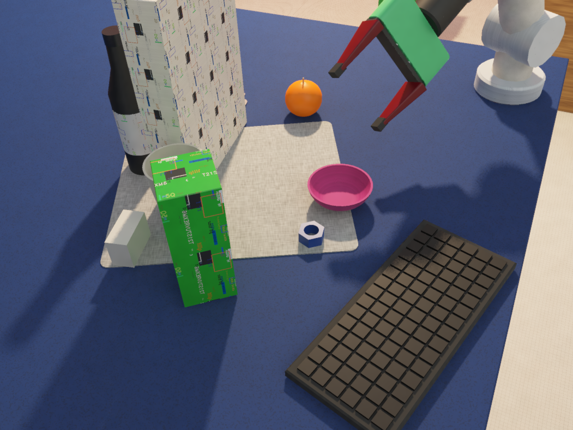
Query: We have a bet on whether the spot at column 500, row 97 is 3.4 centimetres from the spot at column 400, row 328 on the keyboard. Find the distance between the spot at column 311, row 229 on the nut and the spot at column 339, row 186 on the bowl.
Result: 10.3 centimetres.
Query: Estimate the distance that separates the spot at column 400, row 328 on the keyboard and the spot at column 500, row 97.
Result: 53.2 centimetres.
